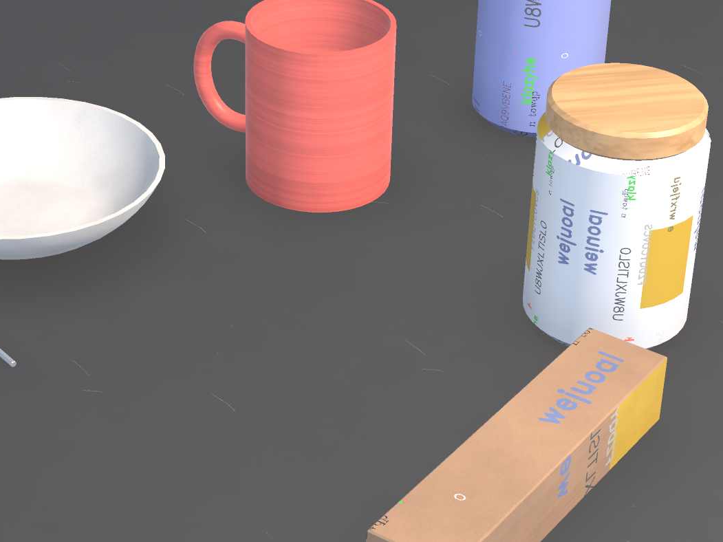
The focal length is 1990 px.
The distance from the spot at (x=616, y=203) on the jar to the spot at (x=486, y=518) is 191 millimetres.
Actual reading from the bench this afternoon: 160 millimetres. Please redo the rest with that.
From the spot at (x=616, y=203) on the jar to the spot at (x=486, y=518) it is 160 millimetres.
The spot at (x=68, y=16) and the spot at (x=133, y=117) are 125 millimetres apart.
